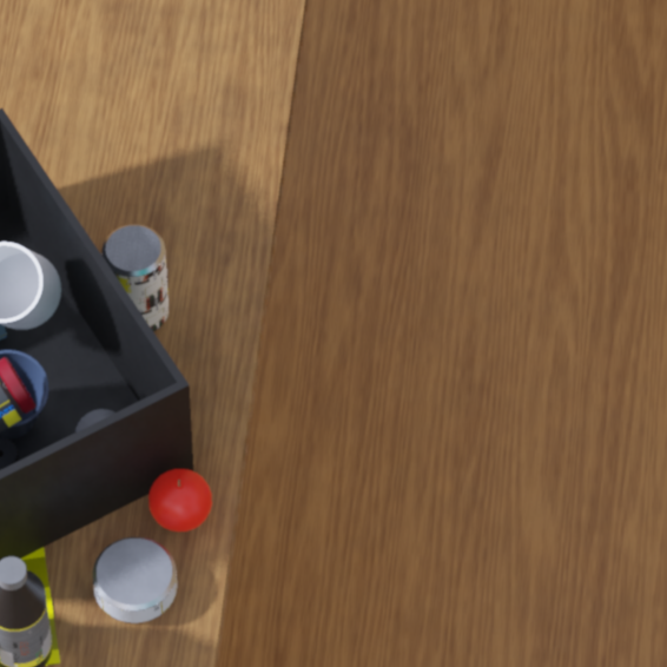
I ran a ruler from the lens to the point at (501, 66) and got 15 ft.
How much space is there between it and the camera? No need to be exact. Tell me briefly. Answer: It's 15 ft away.
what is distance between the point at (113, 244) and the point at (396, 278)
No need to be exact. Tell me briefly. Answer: 3 ft
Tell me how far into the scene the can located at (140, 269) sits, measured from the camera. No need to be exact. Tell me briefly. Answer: 12 ft from the camera.
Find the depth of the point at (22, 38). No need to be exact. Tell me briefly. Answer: The depth is 13 ft.
